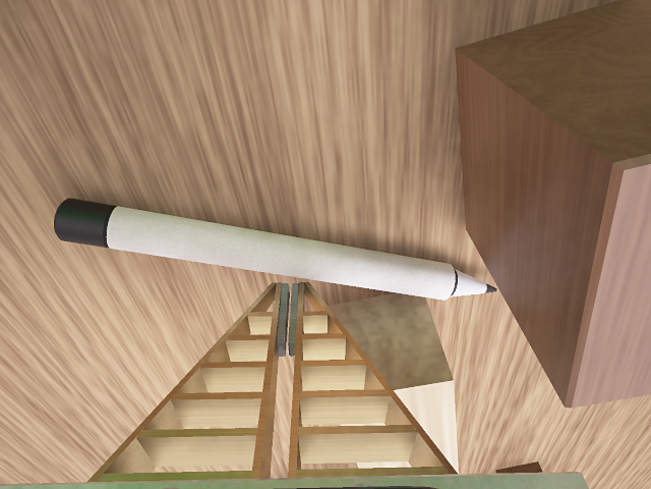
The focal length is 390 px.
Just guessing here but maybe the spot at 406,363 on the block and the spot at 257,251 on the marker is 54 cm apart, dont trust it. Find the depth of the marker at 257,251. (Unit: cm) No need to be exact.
12 cm
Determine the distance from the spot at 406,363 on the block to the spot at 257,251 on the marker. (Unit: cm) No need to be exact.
6 cm
